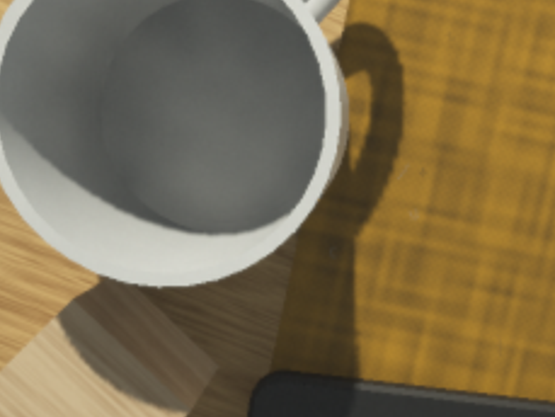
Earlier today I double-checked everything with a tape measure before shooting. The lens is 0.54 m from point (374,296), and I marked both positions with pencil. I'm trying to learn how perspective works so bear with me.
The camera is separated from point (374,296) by 0.54 m.
